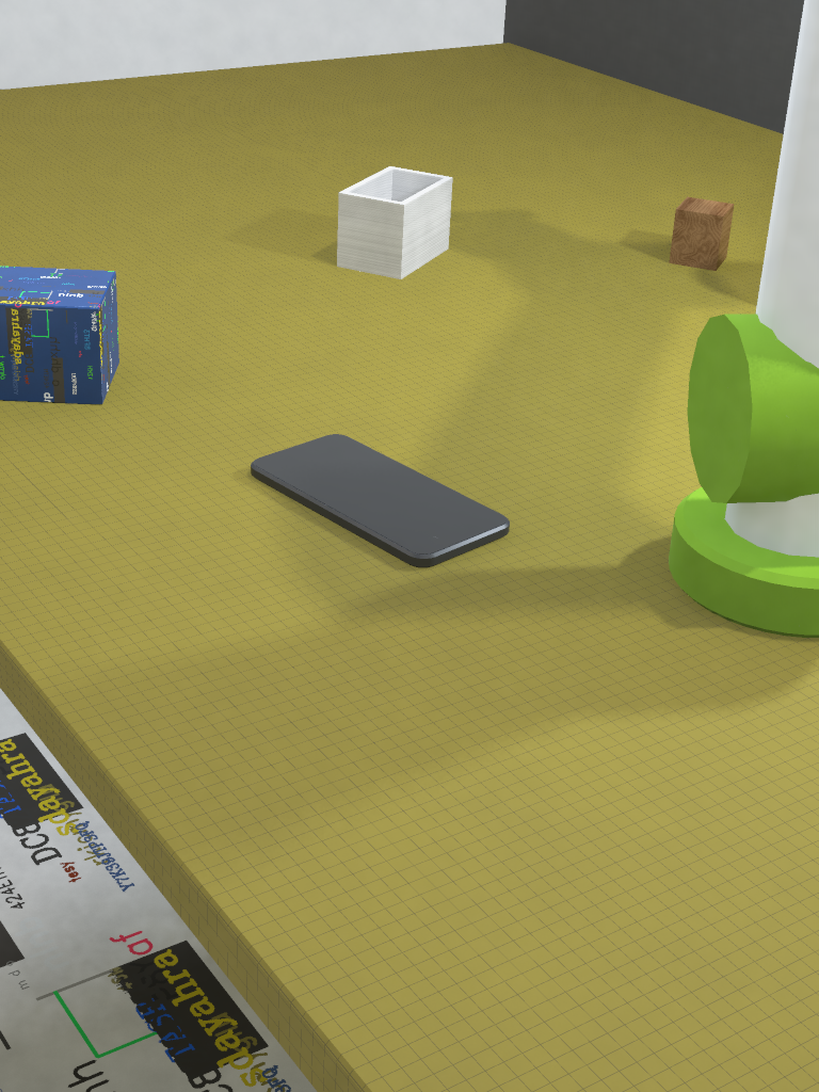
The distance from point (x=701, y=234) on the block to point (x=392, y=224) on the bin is 259 millimetres.
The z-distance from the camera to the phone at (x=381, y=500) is 950 millimetres.
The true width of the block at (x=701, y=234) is 47 millimetres.
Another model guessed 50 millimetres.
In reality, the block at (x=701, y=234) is 47 millimetres wide.
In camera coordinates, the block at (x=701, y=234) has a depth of 1358 millimetres.
